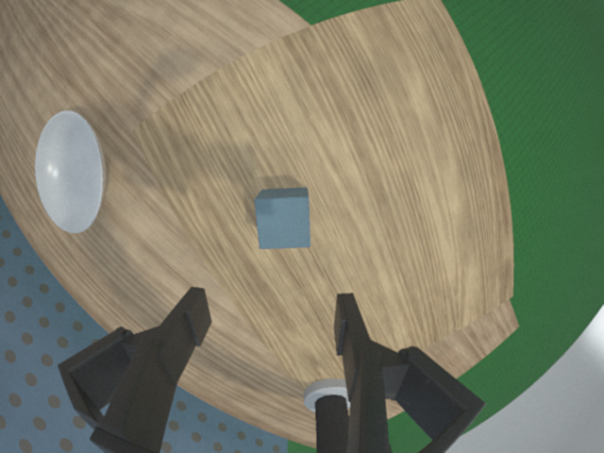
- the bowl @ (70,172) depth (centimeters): 23.4
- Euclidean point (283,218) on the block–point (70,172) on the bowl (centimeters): 30.7
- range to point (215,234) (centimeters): 26.7
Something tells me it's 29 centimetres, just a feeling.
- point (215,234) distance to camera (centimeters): 26.7
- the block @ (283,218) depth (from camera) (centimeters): 21.3
